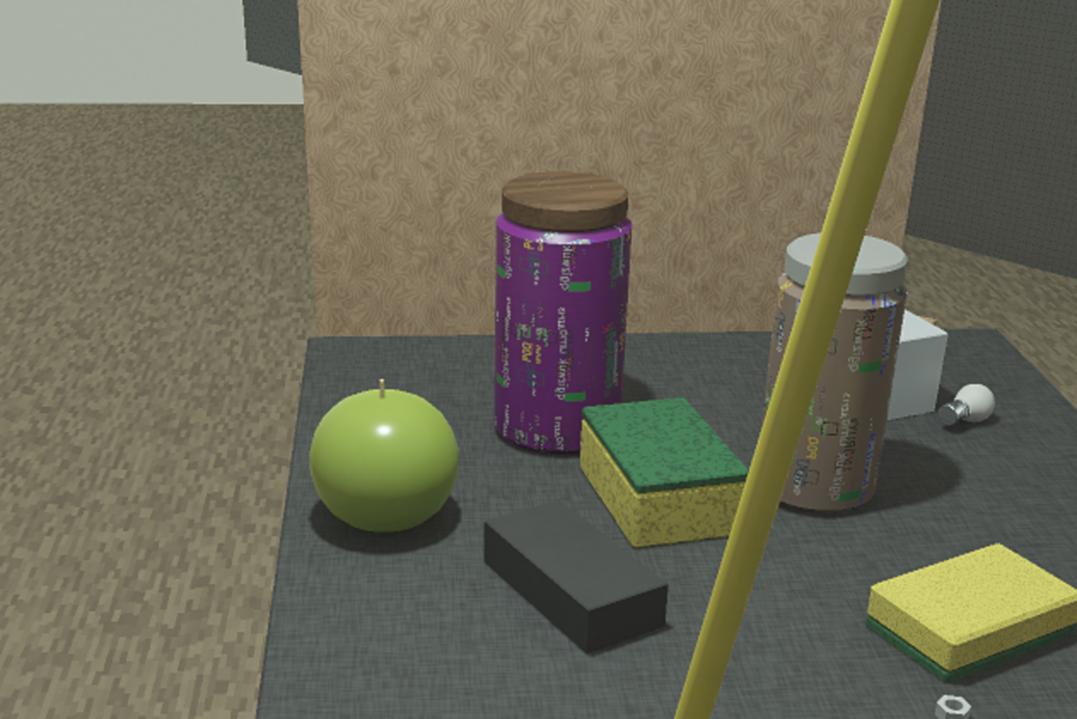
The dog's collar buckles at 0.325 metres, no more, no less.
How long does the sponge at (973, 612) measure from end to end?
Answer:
Around 0.093 metres, longest side.
